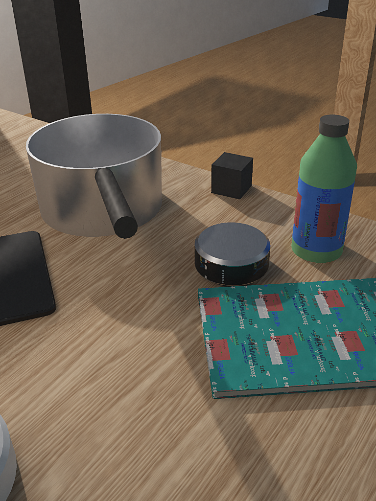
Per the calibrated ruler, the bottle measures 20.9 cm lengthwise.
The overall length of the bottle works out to 20.9 cm.
